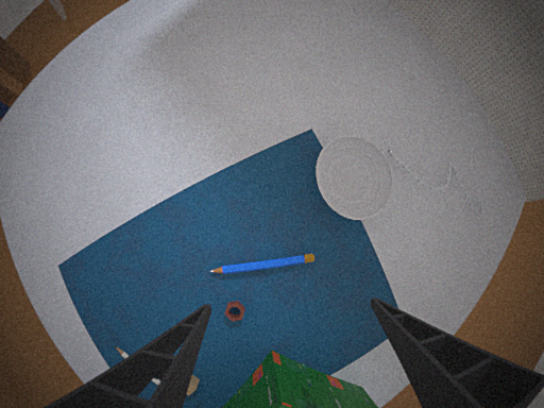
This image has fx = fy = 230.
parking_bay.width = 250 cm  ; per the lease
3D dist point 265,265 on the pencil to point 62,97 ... 41.5 cm
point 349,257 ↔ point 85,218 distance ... 32.9 cm
